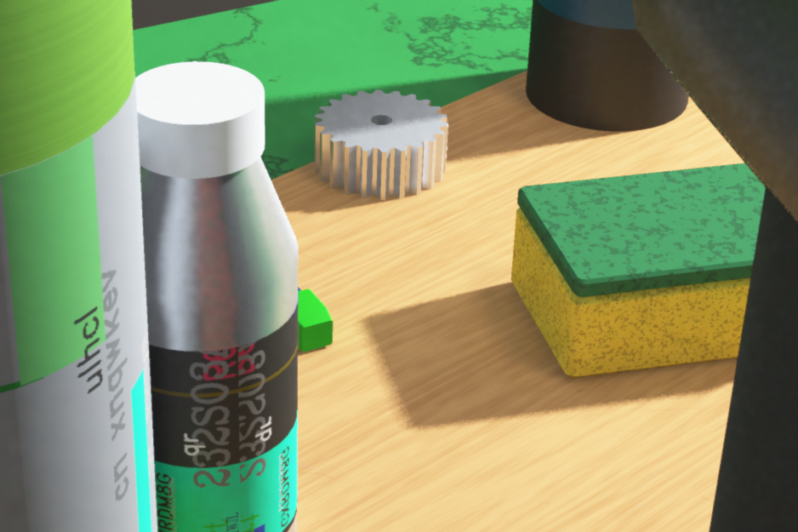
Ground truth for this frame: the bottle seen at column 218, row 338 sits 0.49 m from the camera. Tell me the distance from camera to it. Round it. 0.49 m
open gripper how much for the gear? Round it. About 0.05 m
